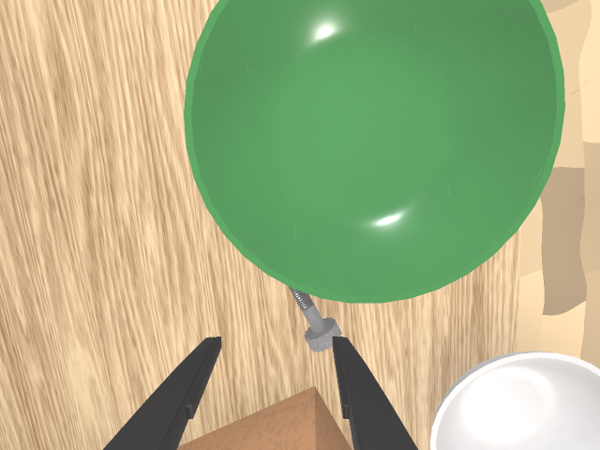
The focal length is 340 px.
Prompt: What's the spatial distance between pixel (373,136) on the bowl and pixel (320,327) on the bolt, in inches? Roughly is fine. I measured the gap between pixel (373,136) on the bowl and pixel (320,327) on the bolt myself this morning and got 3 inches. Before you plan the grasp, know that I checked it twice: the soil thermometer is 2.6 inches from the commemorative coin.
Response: According to the information above, 3 inches.

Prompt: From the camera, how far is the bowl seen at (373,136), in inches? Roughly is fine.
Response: 5 inches.

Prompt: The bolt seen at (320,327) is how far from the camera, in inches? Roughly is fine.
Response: 5 inches from the camera.

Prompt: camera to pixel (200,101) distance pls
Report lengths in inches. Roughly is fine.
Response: 4 inches from the camera.

